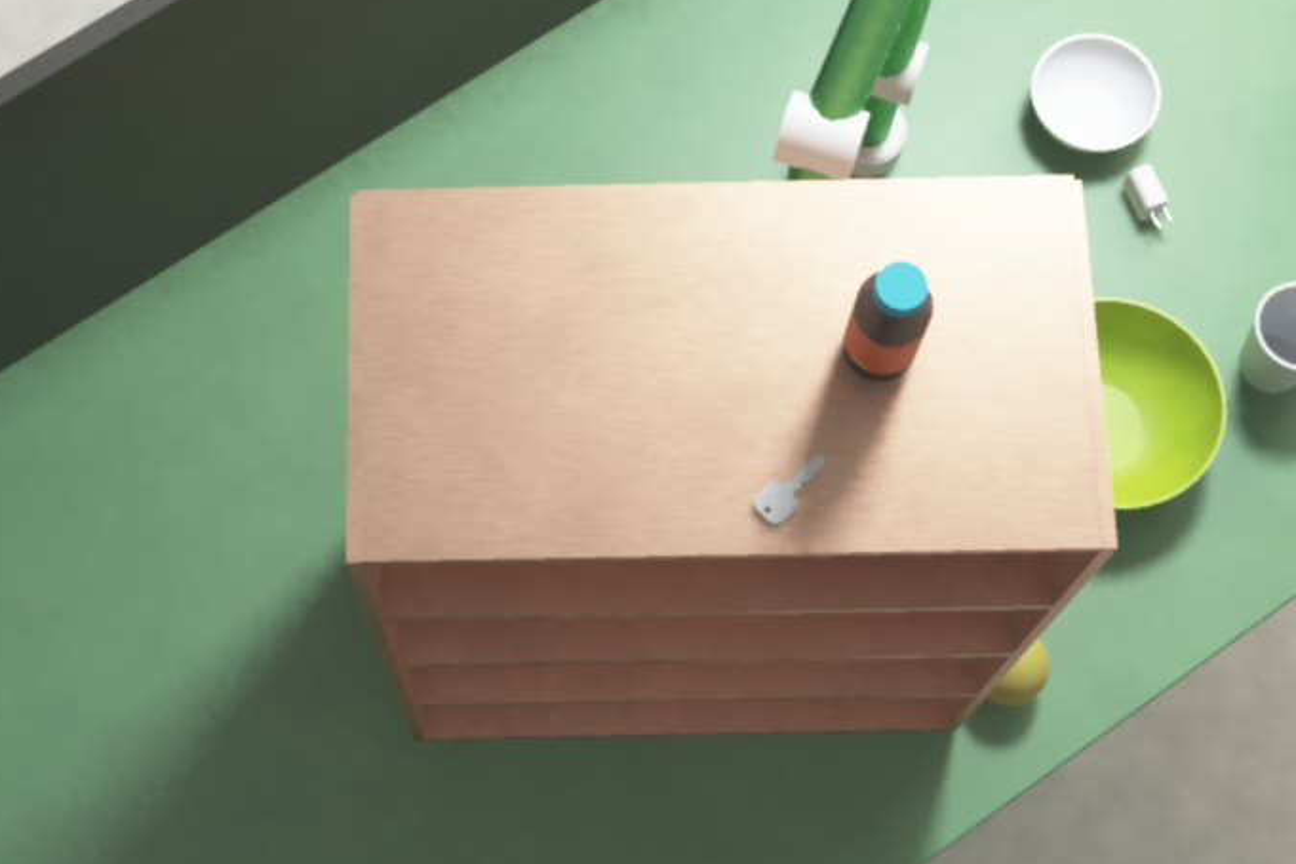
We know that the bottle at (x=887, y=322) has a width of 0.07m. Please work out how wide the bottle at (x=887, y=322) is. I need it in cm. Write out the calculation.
Actual size = 7.0 cm (given)
So the width is 7.0 cm.
